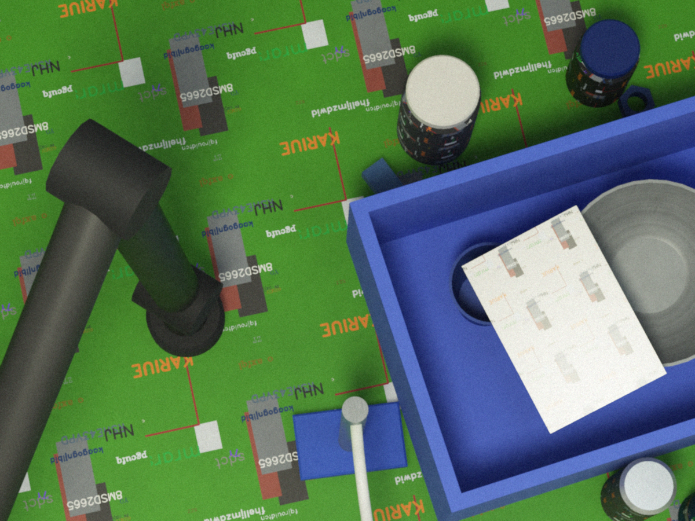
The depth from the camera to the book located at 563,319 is 1.89 metres.
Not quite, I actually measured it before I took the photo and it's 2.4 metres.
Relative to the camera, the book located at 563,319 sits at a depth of 2.4 metres.
